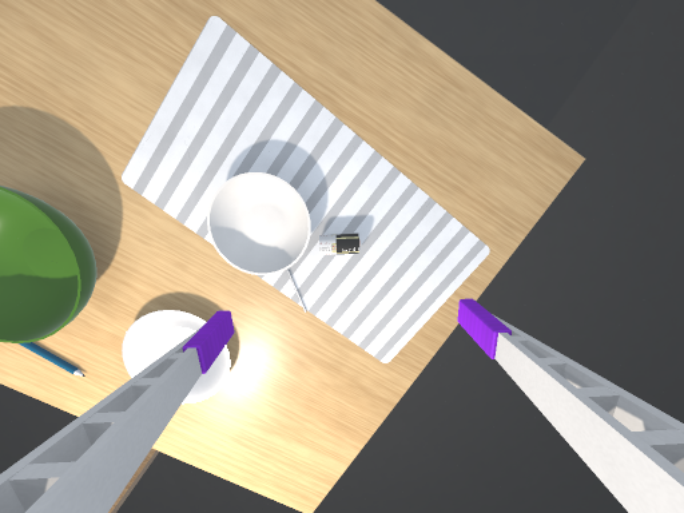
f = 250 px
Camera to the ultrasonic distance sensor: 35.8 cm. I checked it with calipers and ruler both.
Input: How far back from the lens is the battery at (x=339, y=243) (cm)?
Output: 30.9 cm.
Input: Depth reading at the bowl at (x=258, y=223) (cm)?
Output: 32.4 cm.
